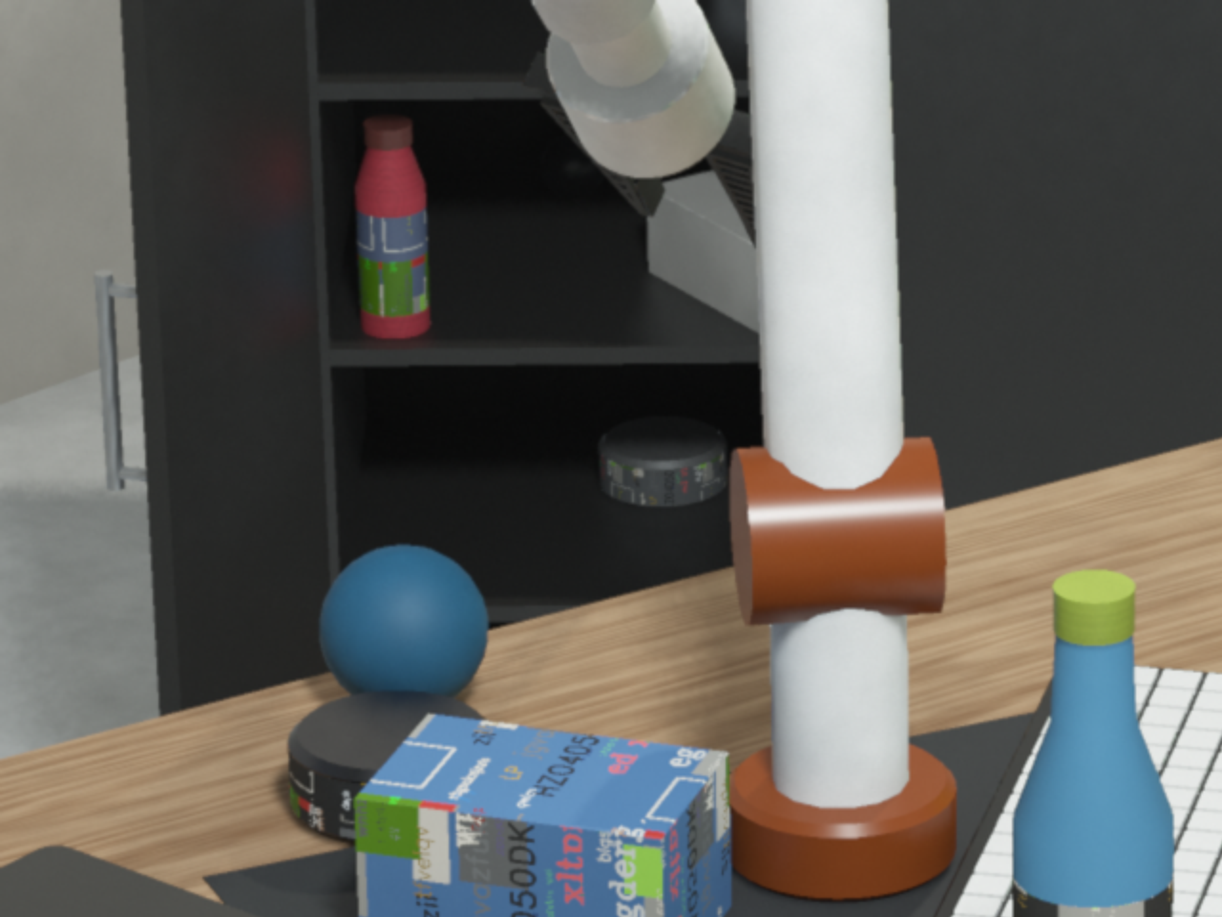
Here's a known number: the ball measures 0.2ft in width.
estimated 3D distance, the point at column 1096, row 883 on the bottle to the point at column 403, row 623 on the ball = 1.4ft
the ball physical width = 0.2ft
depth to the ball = 9.2ft
